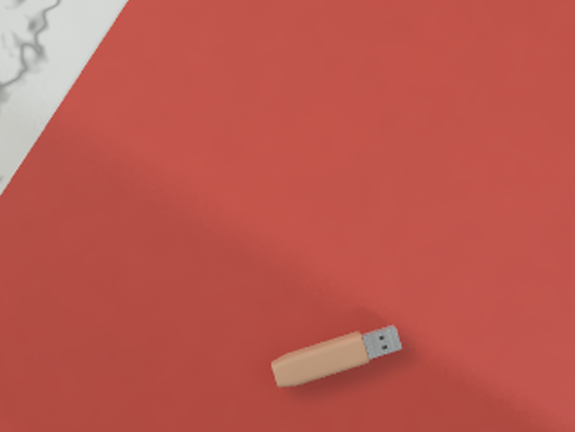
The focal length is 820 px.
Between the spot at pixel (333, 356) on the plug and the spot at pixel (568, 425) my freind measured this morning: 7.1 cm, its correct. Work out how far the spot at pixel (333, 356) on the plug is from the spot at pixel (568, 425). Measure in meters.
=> 0.071m.
